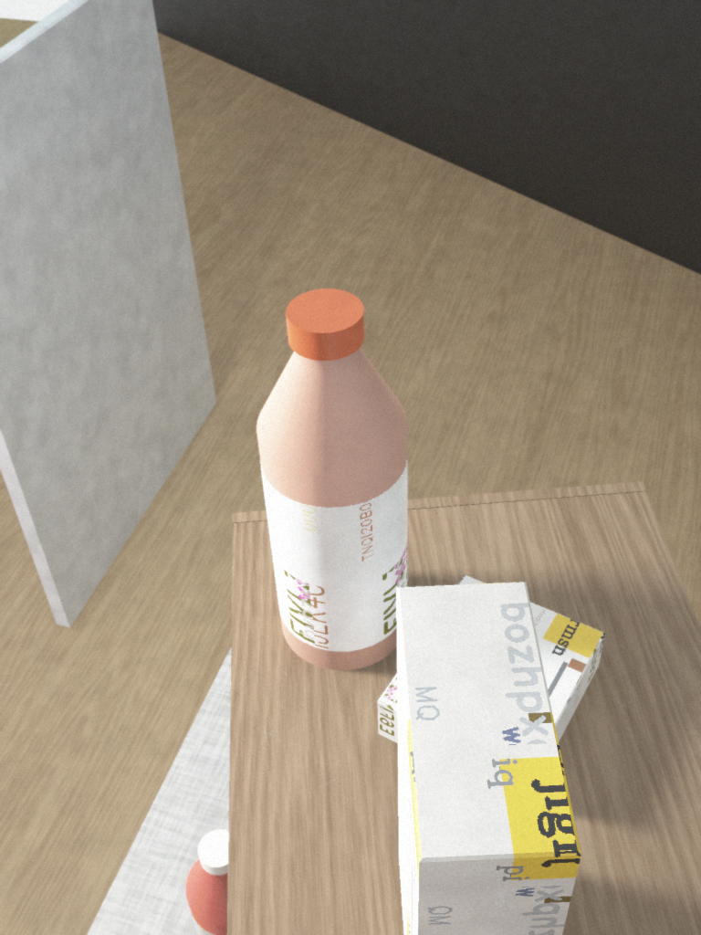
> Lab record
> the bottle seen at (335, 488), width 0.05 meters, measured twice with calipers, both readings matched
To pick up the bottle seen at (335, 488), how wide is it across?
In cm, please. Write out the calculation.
Actual size ≈ 5.0 cm (your figure)
So the width is 5.0 cm.
